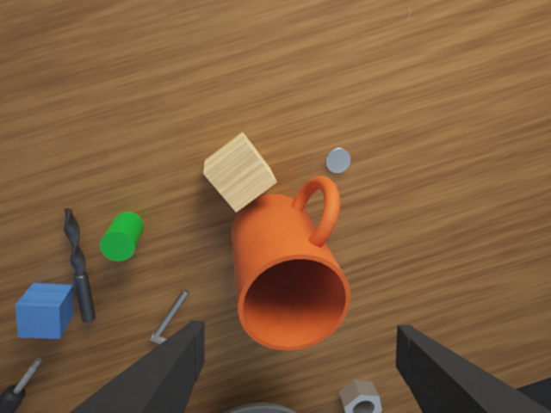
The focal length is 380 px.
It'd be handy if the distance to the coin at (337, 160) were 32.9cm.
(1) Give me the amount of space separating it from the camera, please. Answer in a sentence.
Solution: The depth of the coin at (337, 160) is 31.2cm.
